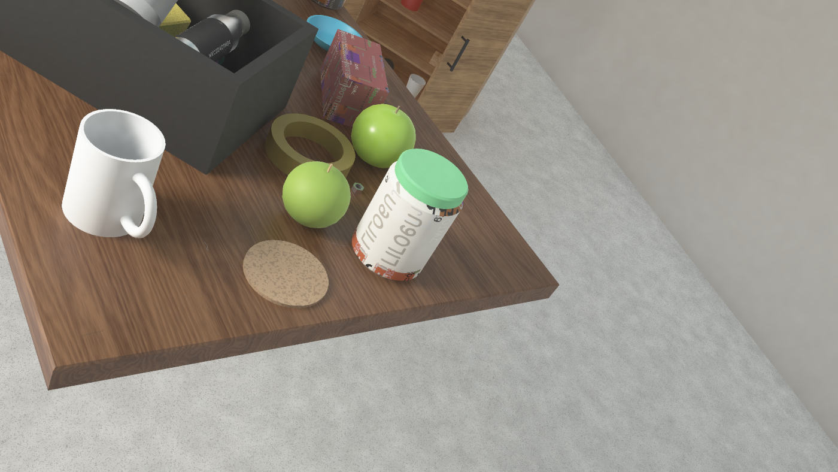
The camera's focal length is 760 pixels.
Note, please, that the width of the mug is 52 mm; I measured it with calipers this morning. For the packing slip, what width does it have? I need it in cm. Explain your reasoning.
Physical size = 5.2 cm (given)
So the width is 5.2 cm.
